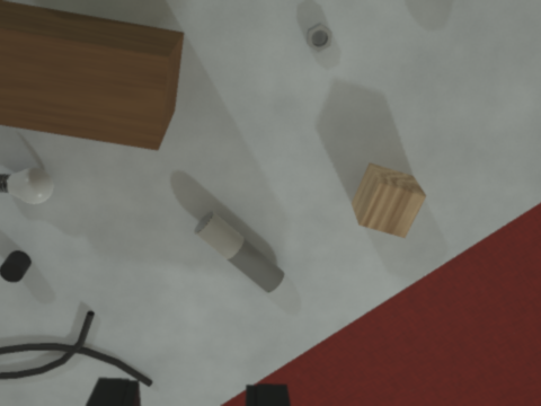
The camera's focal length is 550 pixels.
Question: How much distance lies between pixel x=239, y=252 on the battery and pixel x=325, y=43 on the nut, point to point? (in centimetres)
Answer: 13.7

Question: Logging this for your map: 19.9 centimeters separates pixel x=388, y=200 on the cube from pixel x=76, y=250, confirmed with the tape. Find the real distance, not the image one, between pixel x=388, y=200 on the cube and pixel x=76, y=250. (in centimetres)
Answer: 19.9

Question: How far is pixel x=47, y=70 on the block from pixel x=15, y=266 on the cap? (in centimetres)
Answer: 15.5

